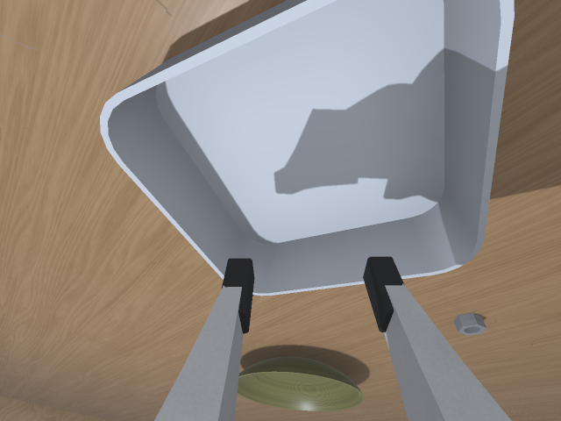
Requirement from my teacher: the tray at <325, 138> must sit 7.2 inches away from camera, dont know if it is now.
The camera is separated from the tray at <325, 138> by 5.2 inches.
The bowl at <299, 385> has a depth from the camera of 15.7 inches.
